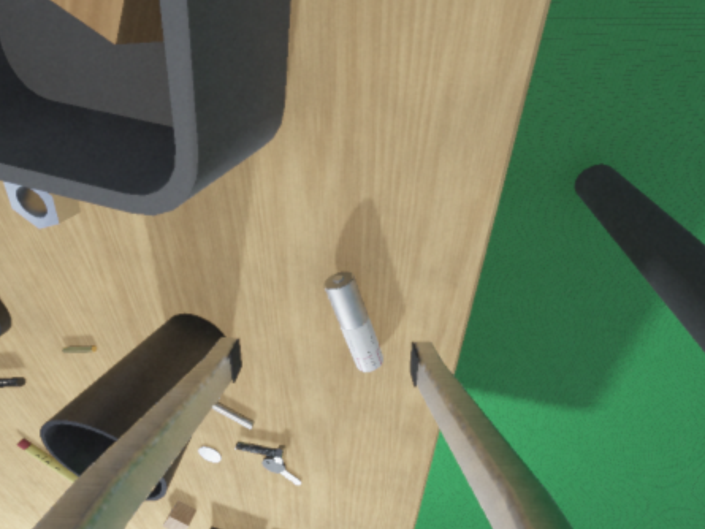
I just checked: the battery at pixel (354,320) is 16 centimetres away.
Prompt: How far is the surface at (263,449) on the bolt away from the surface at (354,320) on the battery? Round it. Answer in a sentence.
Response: The vector from the surface at (263,449) on the bolt to the surface at (354,320) on the battery has a length of 15 centimetres.

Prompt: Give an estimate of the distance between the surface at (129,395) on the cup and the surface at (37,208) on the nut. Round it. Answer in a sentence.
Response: Measured in 3D, the distance from the surface at (129,395) on the cup to the surface at (37,208) on the nut is 10 centimetres.

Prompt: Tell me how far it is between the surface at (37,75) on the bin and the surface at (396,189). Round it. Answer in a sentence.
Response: A string stretched from the surface at (37,75) on the bin to the surface at (396,189) would measure 15 centimetres.

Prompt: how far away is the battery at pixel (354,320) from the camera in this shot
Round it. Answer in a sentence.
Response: In camera coordinates, the battery at pixel (354,320) has a depth of 16 centimetres.

